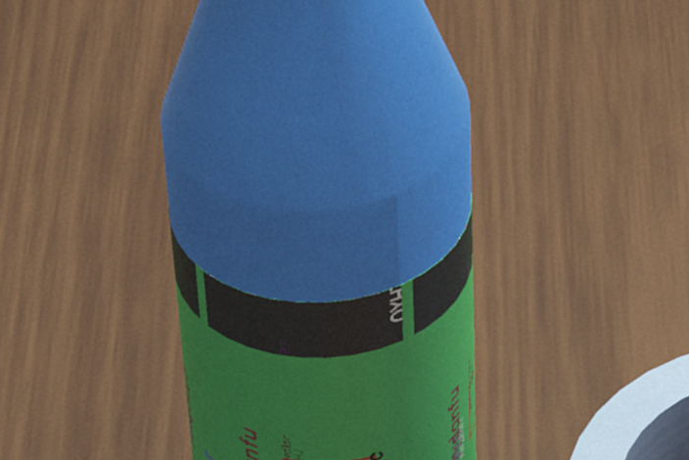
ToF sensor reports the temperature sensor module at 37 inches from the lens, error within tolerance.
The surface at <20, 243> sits 31 inches from the camera.
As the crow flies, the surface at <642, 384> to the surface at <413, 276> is 4 inches.
